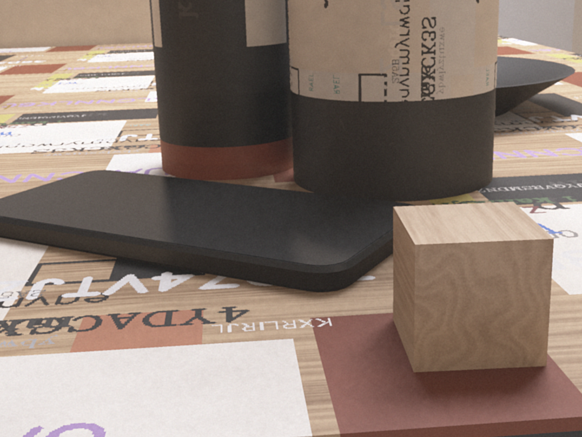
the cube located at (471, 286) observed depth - 7.5 inches
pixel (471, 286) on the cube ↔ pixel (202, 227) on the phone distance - 4.6 inches
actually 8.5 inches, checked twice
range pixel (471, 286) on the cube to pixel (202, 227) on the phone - 8.5 inches
